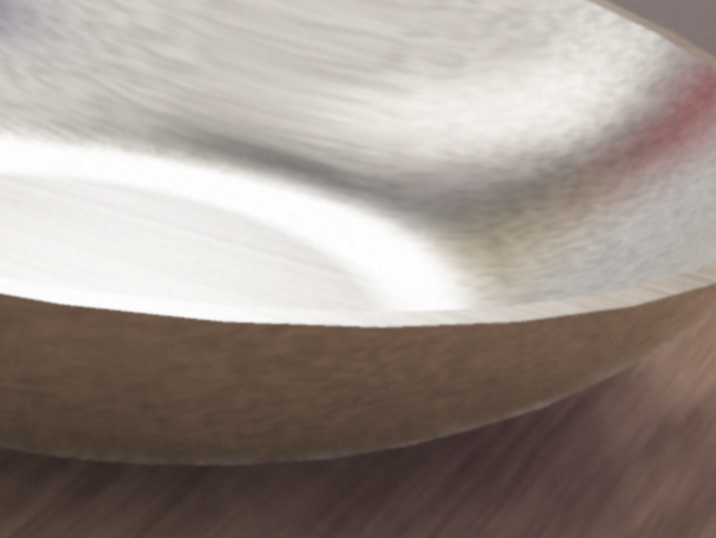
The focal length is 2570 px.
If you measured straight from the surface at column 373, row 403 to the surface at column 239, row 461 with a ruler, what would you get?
Around 2 cm, point to point.
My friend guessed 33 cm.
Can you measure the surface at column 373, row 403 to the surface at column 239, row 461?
Roughly 2 cm.
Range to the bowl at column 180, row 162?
Maybe 33 cm.
